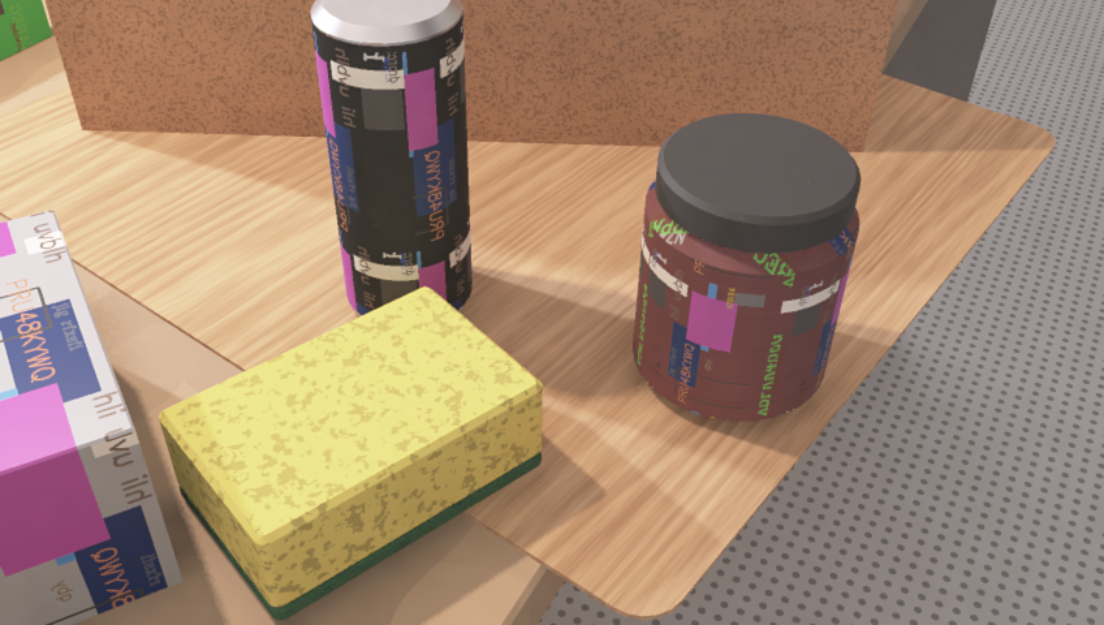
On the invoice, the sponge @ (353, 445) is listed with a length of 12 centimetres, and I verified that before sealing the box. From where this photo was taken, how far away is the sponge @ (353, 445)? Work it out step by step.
Real size ~ 12.0 cm (given)
Opposite edges: (204, 527), (499, 348)
Size in pixels = sqrt((499 - 204)**2 + (527 - 348)**2) = 345 px
Focal length ~ 1120 px
Distance = focal length * real size / size in pixels = 1120 * 12.0 / 345 = 39.0 cm
